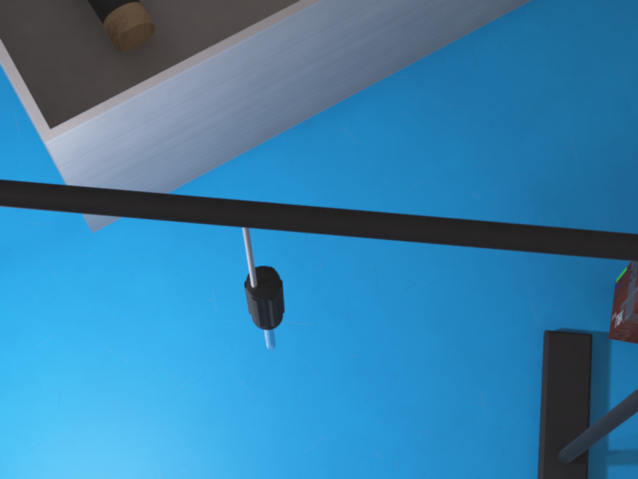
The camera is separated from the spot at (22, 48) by 95.4 centimetres.
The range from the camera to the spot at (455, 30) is 94.2 centimetres.
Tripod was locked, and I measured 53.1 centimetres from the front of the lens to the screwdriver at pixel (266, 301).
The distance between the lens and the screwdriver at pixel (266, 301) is 53.1 centimetres.
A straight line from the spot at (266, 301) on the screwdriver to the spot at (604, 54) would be 50.2 centimetres long.
